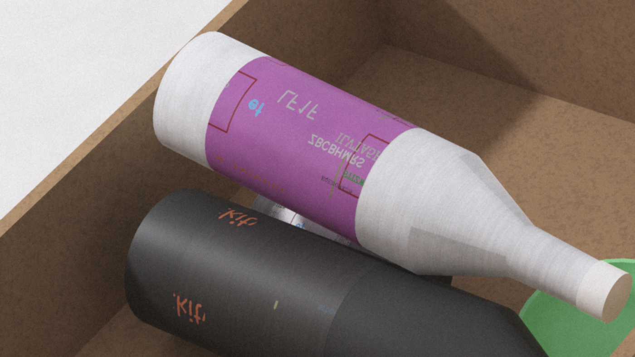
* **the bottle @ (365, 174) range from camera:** 1.45 metres.
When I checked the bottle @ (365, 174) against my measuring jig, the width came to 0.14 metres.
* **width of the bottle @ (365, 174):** 0.14 metres.
